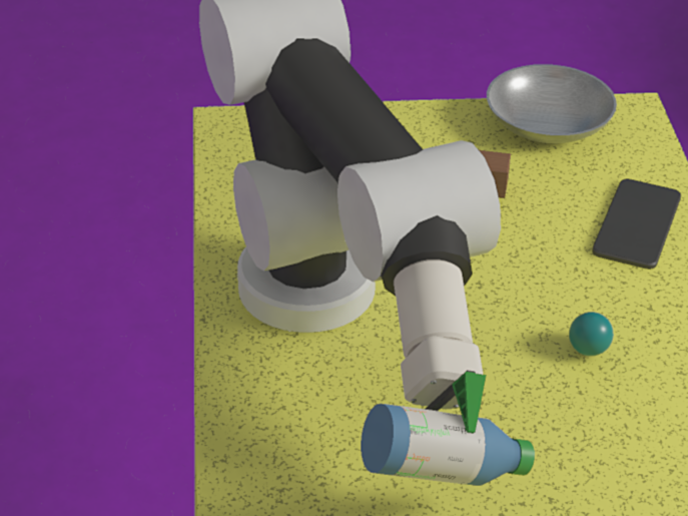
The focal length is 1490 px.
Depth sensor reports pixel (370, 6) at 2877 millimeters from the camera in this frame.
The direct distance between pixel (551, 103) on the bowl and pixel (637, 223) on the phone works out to 198 millimeters.
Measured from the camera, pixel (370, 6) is 2877 millimeters away.
